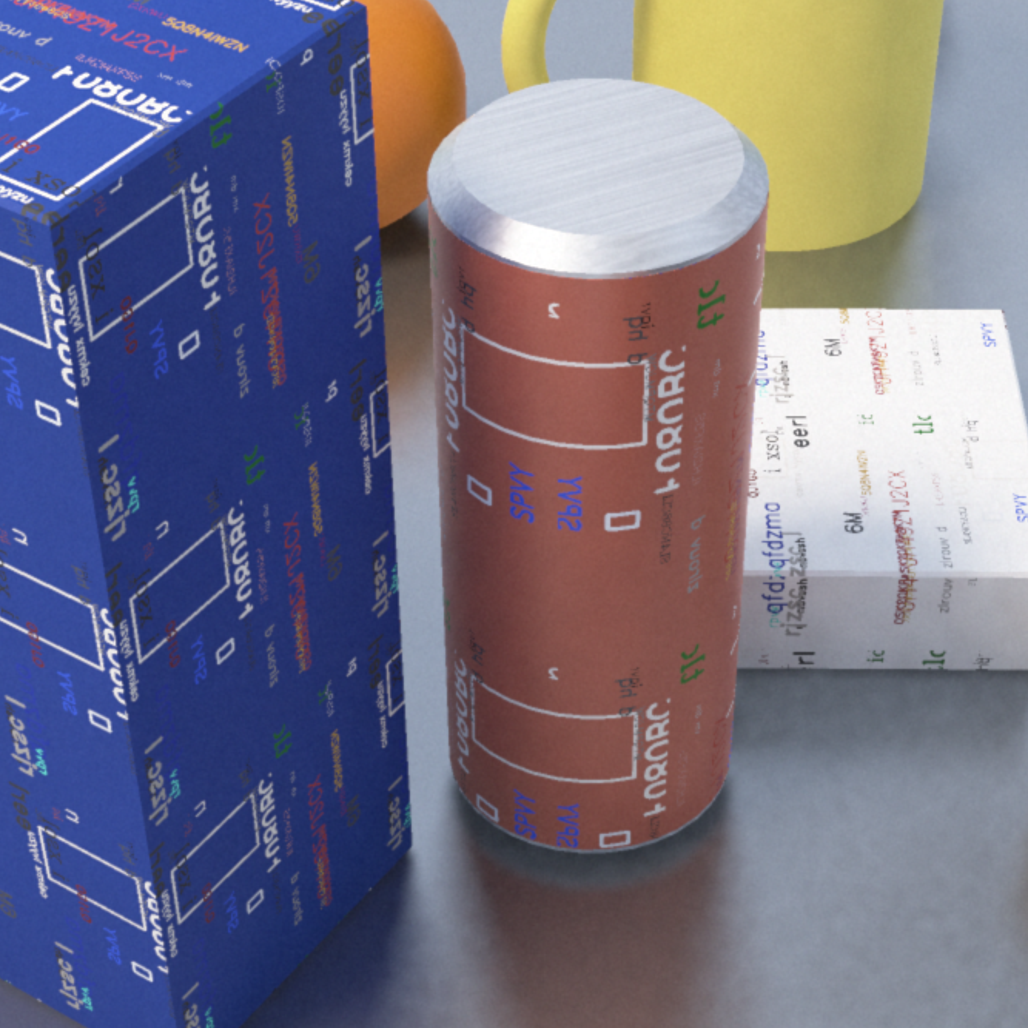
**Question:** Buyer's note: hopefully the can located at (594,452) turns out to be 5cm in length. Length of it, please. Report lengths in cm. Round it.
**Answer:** Approx. 14cm

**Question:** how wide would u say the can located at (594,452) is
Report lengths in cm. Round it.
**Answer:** Approx. 5cm

